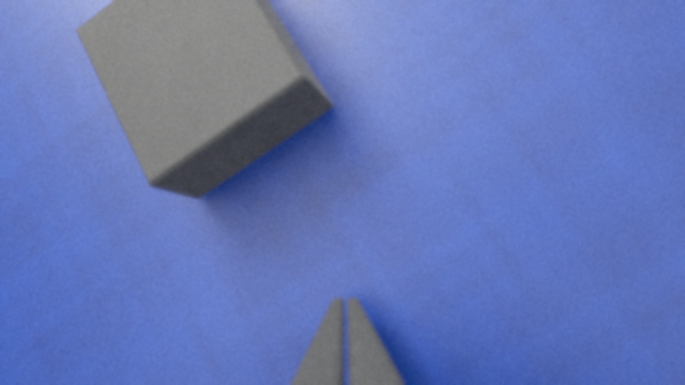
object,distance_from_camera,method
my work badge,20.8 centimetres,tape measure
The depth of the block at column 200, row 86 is 10 centimetres.
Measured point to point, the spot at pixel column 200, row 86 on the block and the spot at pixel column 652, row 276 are 8.6 centimetres apart.
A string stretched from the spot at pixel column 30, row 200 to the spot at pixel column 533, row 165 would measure 11.5 centimetres.
